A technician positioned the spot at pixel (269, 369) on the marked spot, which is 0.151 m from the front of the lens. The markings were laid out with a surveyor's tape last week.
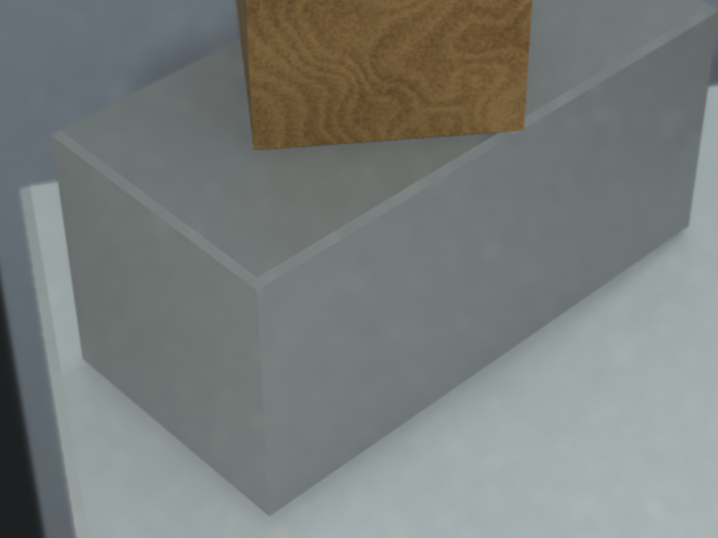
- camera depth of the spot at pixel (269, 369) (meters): 0.151
